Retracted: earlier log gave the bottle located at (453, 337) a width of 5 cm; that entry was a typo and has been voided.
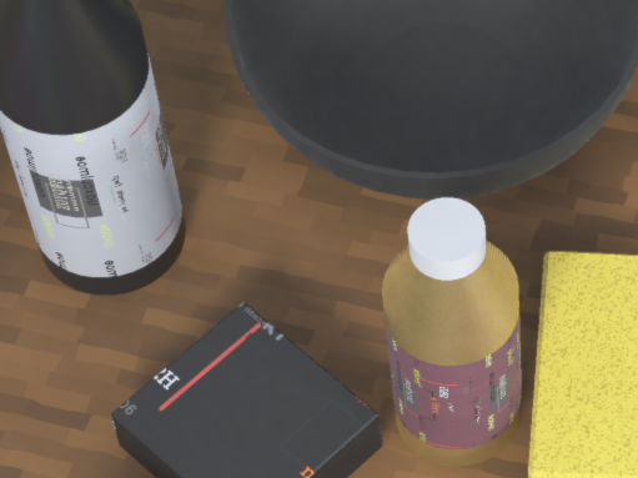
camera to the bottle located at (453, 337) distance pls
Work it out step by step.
Actual size ≈ 5.4 cm
Opposite edges: (386, 333), (519, 330)
Size in pixels = √((519 - 386)² + (333 - 330)²) = 133 px
Focal length ≈ 2550 px
Depth = focal length · actual size / size in pixels = 2550 · 5.4 / 133 = 103.5 cm
